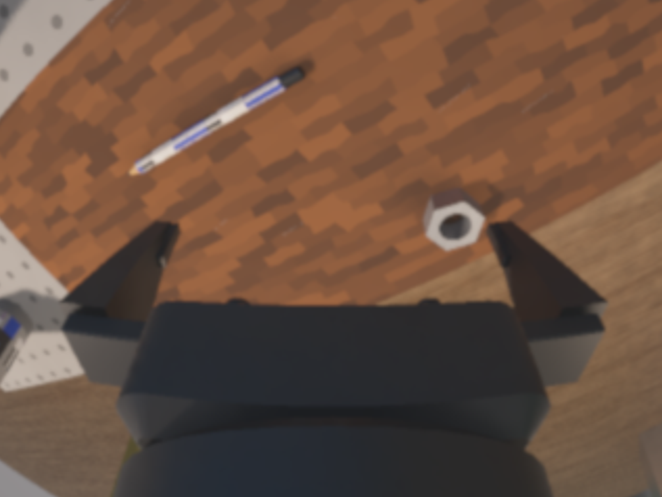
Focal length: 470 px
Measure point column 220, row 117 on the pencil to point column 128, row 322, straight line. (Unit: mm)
approx 180 mm
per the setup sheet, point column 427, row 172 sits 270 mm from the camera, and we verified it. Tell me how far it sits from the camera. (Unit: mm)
Depth: 270 mm.
